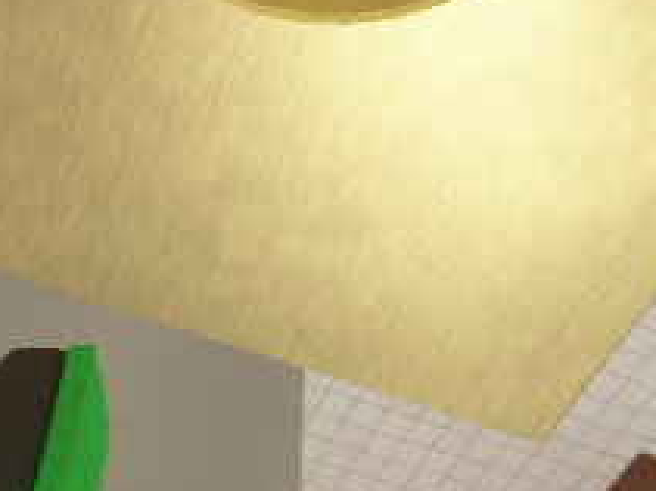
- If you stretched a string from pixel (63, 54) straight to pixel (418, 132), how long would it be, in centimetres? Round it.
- about 12 cm
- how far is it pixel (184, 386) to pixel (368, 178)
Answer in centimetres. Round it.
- about 46 cm
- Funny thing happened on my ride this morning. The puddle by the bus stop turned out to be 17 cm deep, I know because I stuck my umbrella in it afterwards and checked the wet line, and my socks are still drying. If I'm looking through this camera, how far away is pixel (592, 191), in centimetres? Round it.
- about 38 cm
